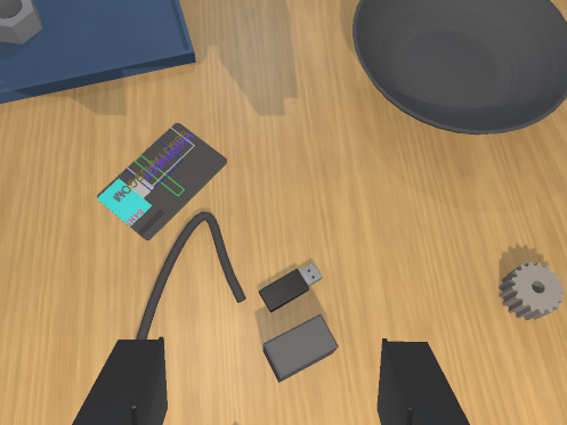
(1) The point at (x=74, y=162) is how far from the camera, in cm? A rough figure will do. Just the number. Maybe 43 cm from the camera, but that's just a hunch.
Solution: 39
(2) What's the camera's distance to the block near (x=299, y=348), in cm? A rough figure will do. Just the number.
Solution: 32
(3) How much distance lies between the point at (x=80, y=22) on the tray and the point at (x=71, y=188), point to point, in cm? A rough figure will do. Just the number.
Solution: 16
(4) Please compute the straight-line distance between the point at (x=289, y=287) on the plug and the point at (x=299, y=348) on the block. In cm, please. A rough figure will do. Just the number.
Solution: 5
